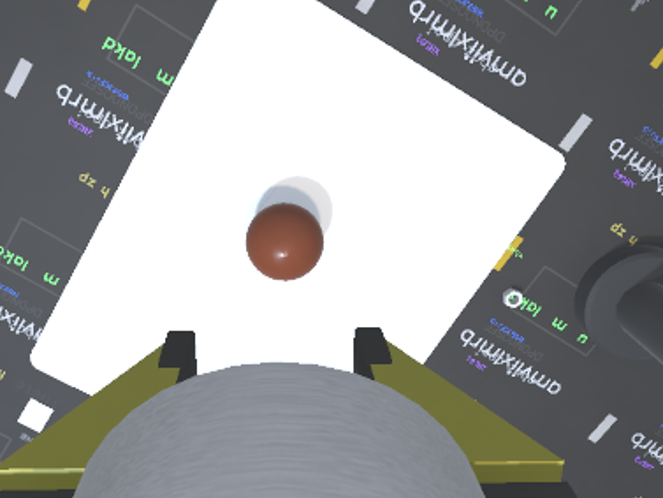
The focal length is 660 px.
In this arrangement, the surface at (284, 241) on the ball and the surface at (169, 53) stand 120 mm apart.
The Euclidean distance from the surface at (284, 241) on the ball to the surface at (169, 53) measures 120 mm.
